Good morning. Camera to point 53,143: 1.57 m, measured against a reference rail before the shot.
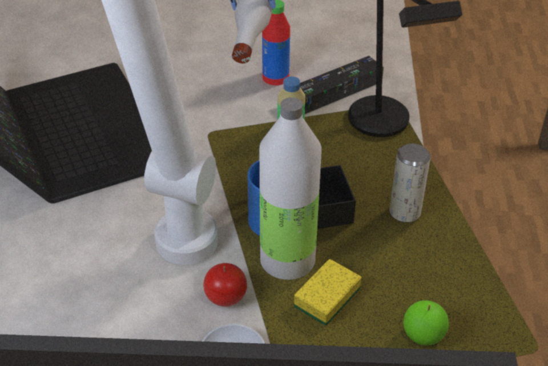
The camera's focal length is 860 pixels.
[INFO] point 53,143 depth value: 1.57 m.
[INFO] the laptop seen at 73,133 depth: 1.59 m.
